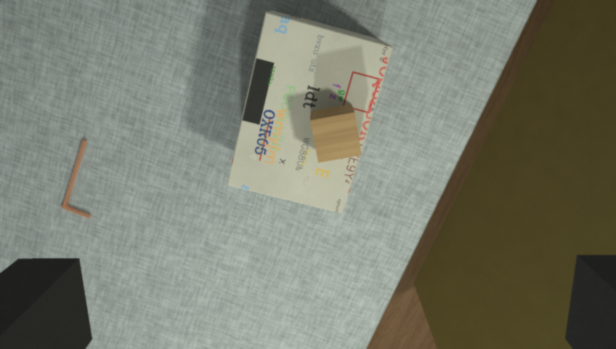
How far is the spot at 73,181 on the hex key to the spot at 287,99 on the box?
0.249 m
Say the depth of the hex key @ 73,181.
0.505 m
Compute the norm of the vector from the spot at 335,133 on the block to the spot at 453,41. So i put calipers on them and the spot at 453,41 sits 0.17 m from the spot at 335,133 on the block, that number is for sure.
0.17 m
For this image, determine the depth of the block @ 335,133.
0.363 m
